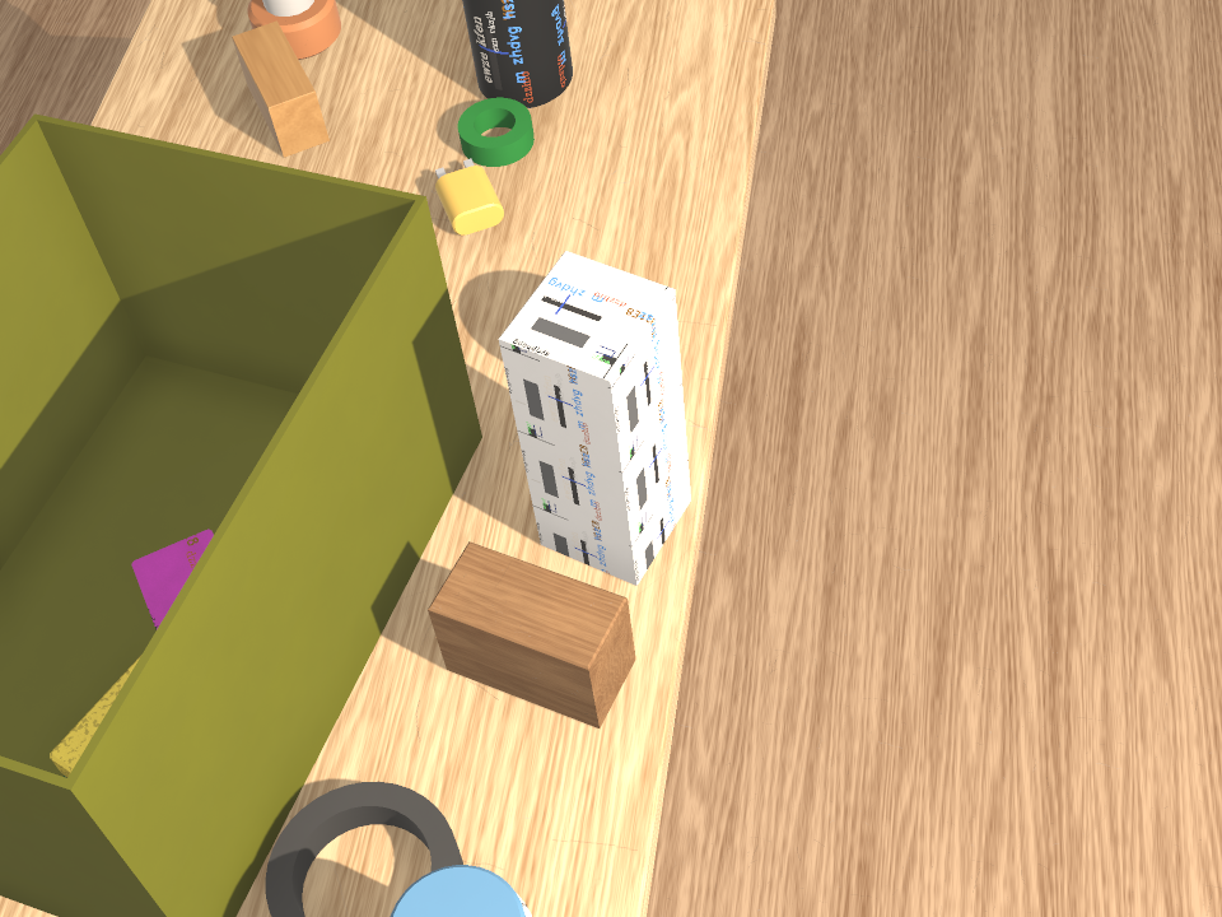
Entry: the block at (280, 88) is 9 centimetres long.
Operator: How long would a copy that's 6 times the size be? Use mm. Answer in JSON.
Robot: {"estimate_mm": 540}
